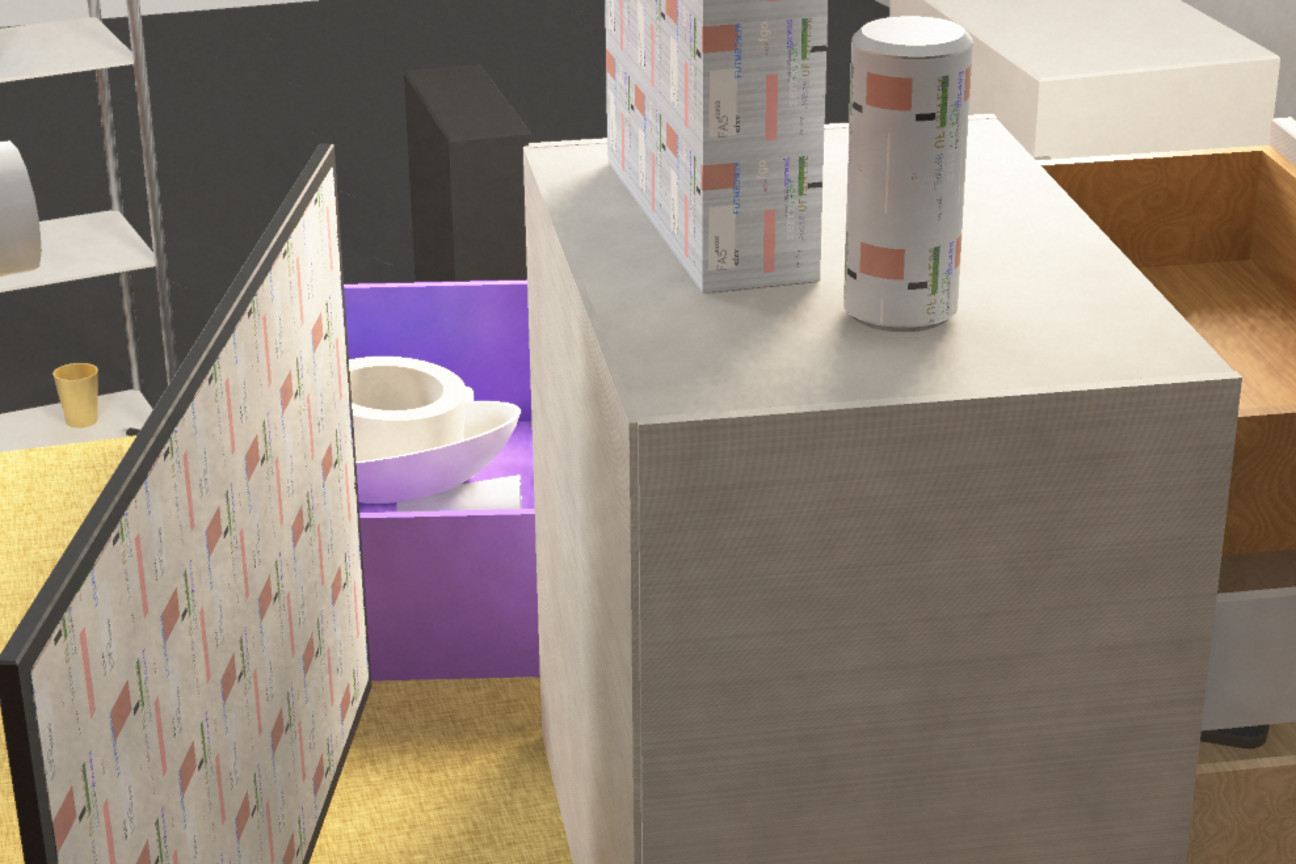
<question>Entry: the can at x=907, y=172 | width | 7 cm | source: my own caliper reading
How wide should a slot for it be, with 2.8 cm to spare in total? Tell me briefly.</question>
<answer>That comes to 9.8 cm.</answer>
